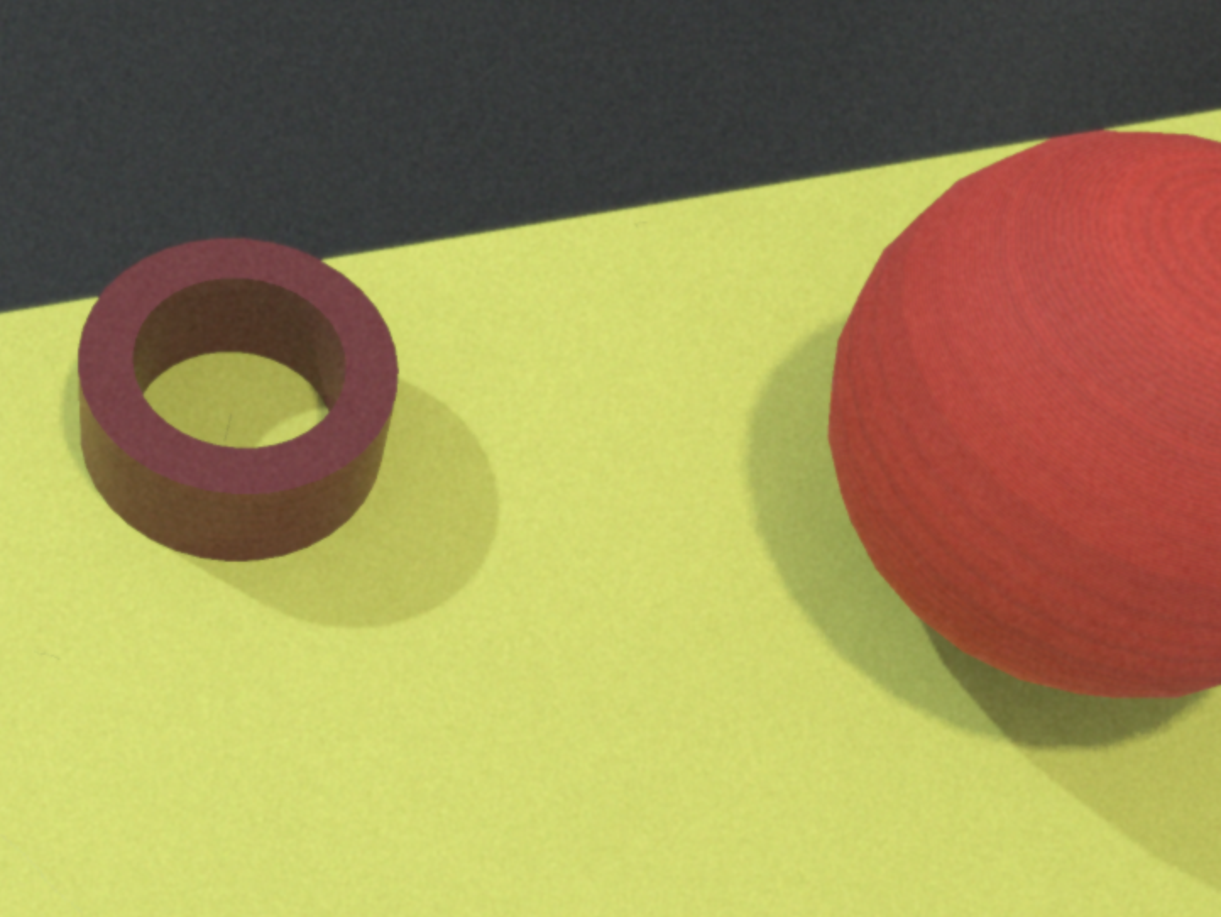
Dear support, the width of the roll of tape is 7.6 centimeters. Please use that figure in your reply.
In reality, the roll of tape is 7.6 centimeters wide.
